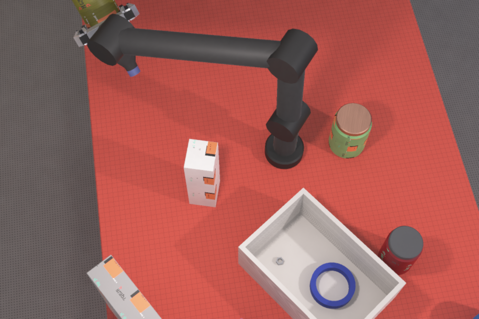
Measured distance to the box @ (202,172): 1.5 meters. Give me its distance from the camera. The distance between the lens and the box @ (202,172) is 1.5 meters.
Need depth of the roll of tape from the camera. In camera coordinates, the roll of tape has a depth of 1.58 meters.
